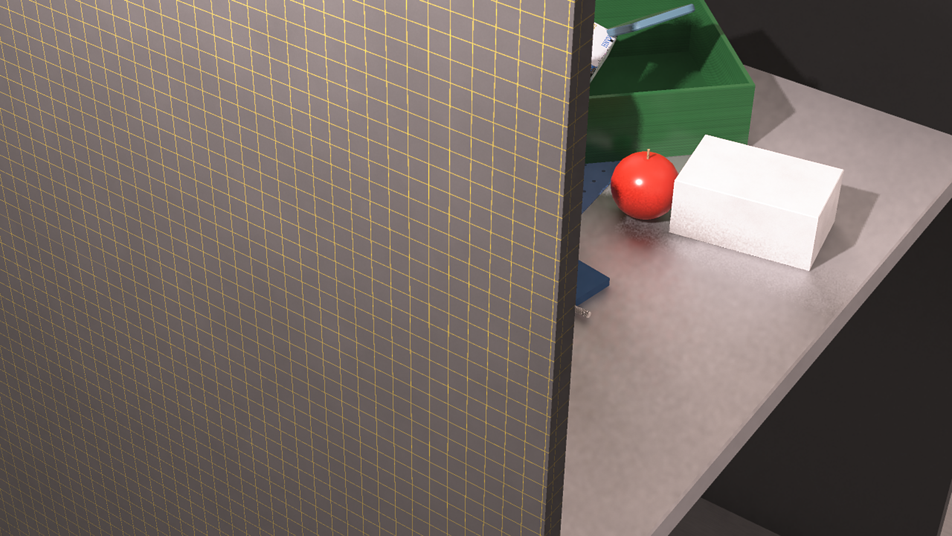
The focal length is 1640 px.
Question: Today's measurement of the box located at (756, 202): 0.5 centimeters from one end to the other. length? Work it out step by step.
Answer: 0.5 centimeters can't be right, so I'll go by the picture.
Distance from the camera ≈ 150.1 cm
Opposite edges: (674, 181), (833, 222)
Size in pixels = √((833 − 674)² + (222 − 181)²) = 164 px
Physical size = distance from the camera × size in pixels / focal length = 150.1 × 164 / 1640 = 15.0 cm
